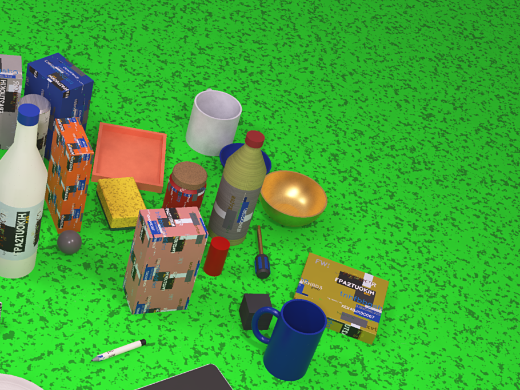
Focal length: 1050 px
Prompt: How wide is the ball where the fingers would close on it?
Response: 0.04 m

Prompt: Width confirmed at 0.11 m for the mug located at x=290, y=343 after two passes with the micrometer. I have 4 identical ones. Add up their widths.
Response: 0.44 m

